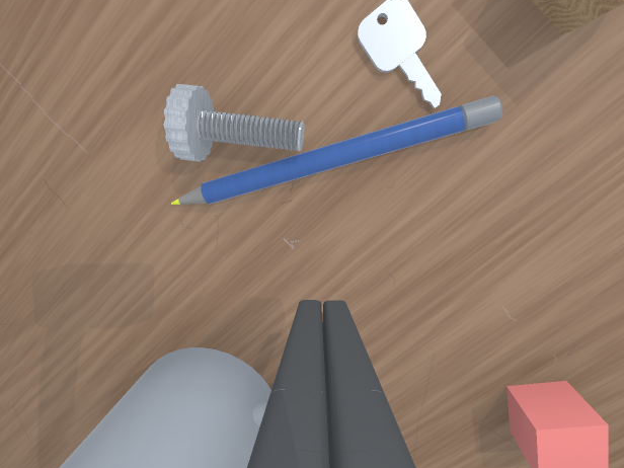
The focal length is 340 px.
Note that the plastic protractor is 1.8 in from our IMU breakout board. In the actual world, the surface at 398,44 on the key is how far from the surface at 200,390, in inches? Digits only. 6.5
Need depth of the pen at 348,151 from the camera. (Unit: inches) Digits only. 5.4
